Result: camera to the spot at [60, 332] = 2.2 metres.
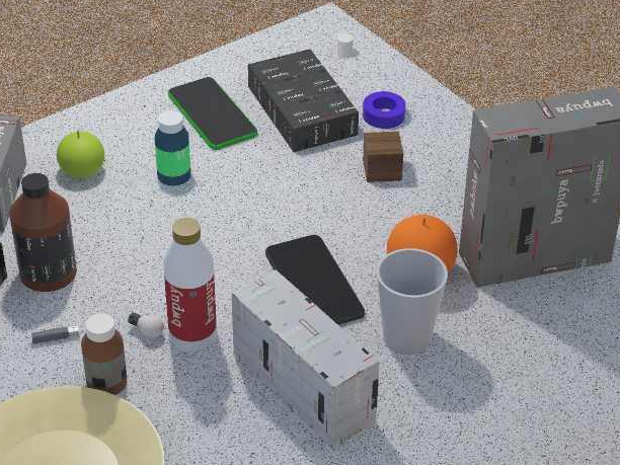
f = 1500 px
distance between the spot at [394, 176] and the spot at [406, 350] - 0.4 metres
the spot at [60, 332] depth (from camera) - 2.2 metres
